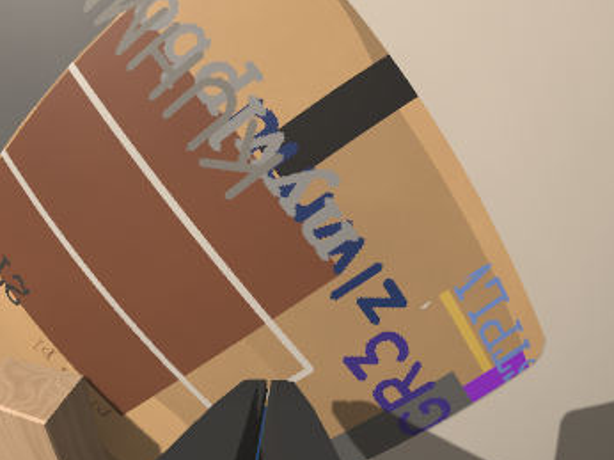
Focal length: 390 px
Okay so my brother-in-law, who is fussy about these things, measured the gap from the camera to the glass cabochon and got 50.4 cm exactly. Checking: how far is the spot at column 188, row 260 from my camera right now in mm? Approx. 111 mm
